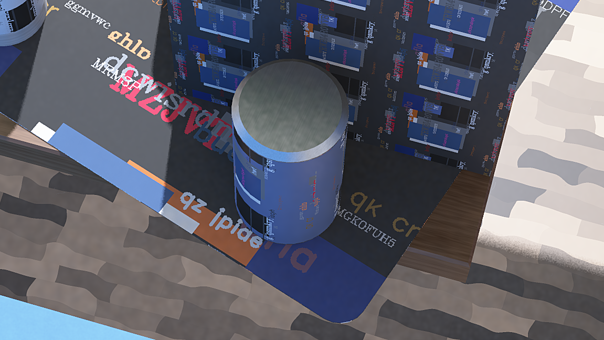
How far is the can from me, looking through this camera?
approximately 33.8 in

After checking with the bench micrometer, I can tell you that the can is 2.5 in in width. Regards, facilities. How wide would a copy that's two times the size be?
5 in

